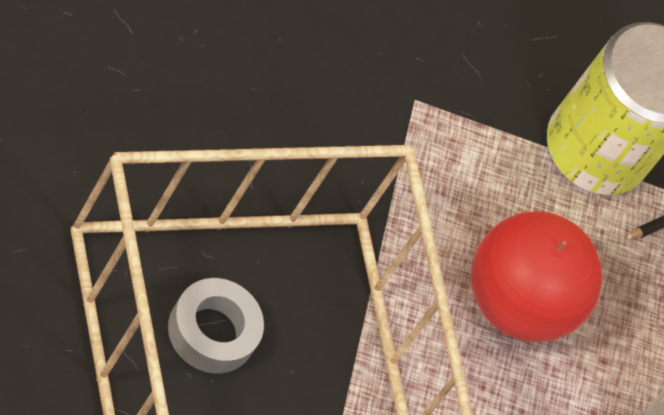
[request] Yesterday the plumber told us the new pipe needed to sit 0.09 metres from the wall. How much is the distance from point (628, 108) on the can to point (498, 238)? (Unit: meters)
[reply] Straight line: 0.12 metres.
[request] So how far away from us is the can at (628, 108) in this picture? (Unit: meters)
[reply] The camera is 2.39 metres from the can at (628, 108).
